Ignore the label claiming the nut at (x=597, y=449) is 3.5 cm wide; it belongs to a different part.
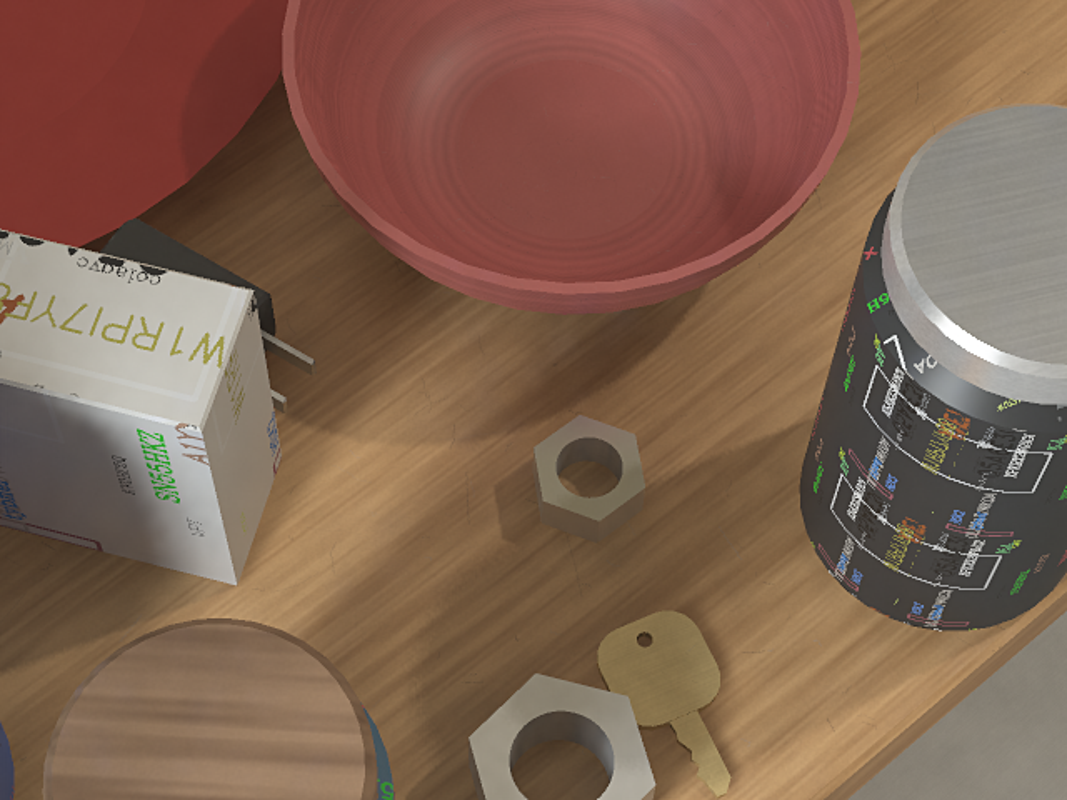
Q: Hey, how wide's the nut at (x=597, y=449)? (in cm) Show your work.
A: Depth ≈ 58.3 cm
Opposite edges: (535, 487), (641, 470)
Size in pixels = √((641 − 535)² + (487 − 470)²) = 107 px
Focal length ≈ 2360 px
Actual size = depth × size in pixels ÷ focal length = 58.3 × 107 ÷ 2360 = 2.6 cm
